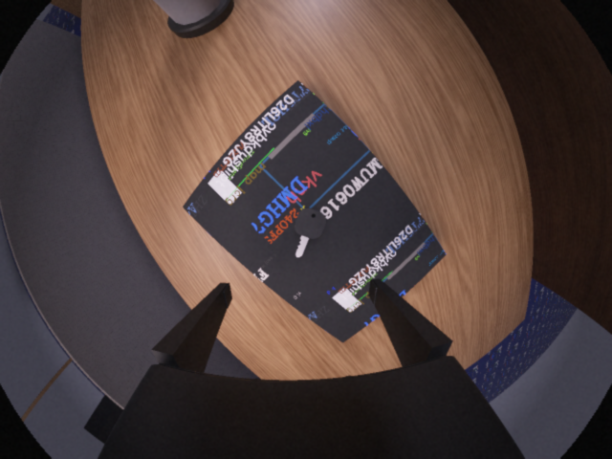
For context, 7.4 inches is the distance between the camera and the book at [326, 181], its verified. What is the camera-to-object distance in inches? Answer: 7.4
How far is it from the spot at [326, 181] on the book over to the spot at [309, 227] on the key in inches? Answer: 1.8
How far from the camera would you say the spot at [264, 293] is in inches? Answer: 10
